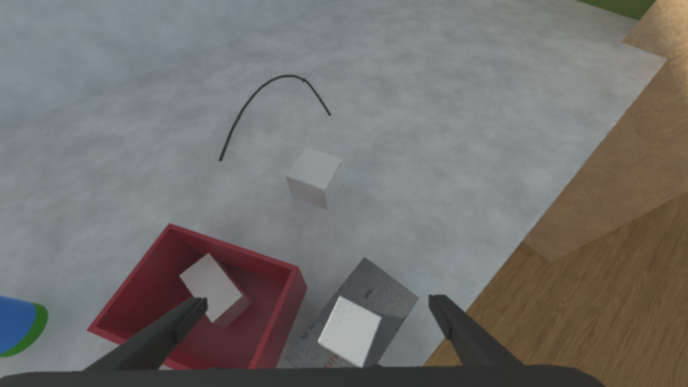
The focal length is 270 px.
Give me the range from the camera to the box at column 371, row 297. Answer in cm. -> 25.4 centimeters
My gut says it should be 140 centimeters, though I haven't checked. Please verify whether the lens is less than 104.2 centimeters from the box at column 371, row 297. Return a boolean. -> true
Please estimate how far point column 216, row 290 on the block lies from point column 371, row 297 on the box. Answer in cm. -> 16.3 centimeters
